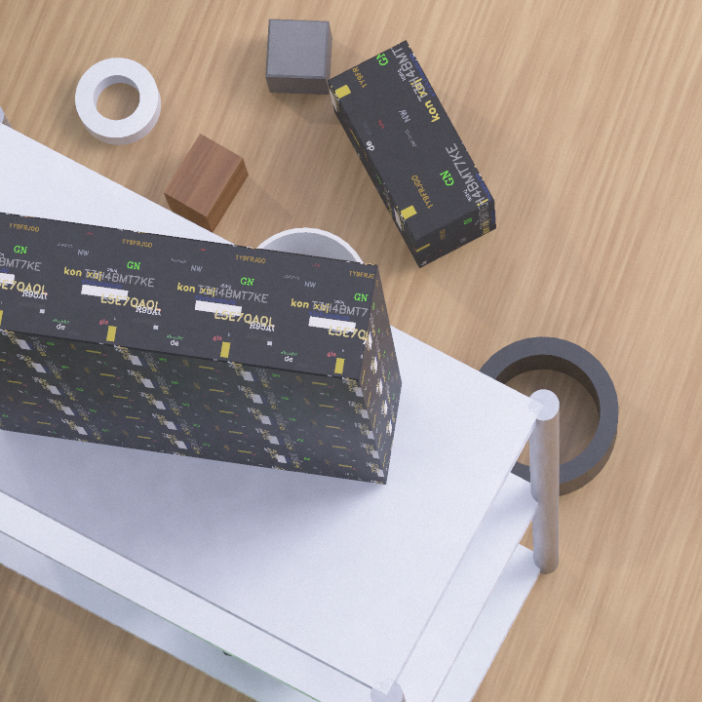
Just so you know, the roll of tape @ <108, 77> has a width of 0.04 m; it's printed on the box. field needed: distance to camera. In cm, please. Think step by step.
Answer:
Real span ~ 4.0 cm (as stated)
Endpoints: (81, 120), (155, 82)
Span in pixels = sqrt((155 - 81)**2 + (120 - 82)**2) = 83 px
Focal length ~ 3640 px
Depth = focal length * real span / span in pixels = 3640 * 4.0 / 83 = 175.4 cm
